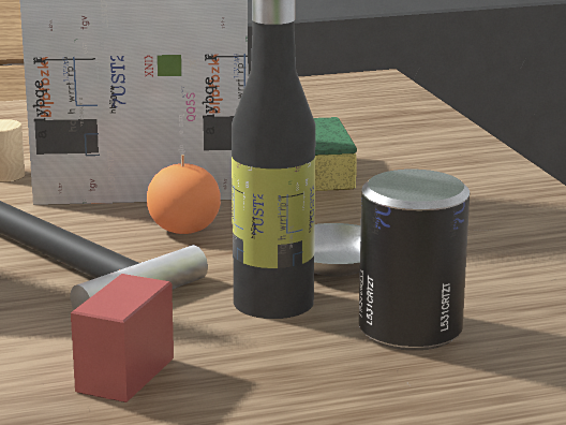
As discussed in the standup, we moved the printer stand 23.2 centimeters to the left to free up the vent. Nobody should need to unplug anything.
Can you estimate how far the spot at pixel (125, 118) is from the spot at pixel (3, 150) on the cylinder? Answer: ~13.8 centimeters
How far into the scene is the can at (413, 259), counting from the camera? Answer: ~97.8 centimeters
